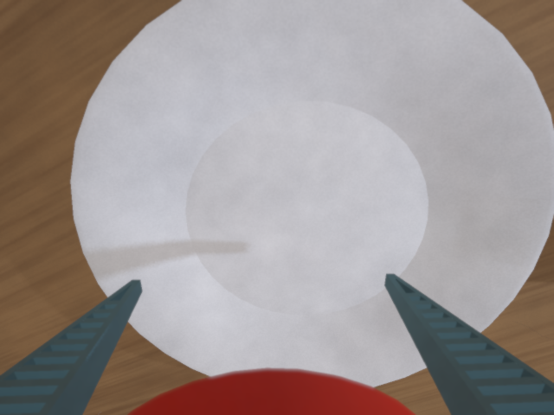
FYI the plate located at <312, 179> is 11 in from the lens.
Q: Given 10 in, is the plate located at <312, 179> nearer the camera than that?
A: No.
